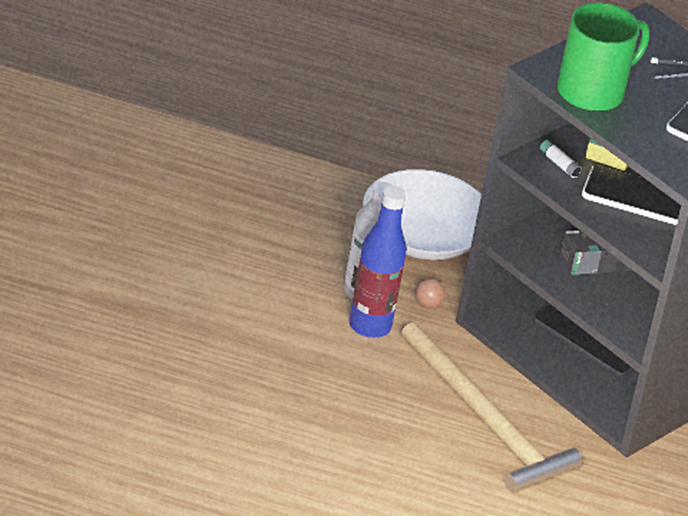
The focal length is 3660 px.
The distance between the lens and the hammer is 4.86 m.
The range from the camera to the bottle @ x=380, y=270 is 4.9 m.
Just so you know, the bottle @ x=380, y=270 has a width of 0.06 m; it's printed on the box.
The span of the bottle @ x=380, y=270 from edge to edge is 0.06 m.
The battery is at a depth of 4.86 m.
